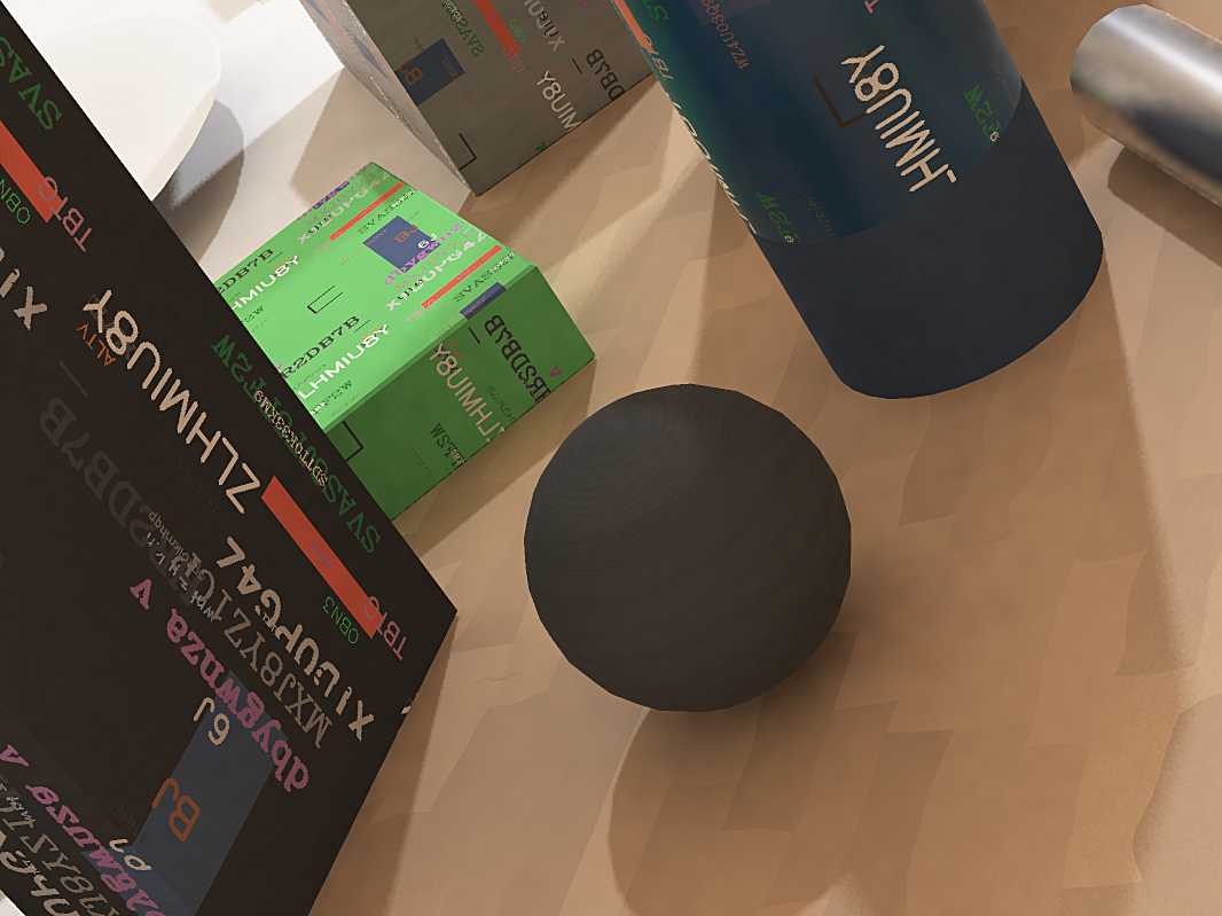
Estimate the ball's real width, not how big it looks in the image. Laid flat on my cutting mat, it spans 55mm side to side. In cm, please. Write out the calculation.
Actual size = 5.5 cm (from the question)
So the width is 5.5 cm.
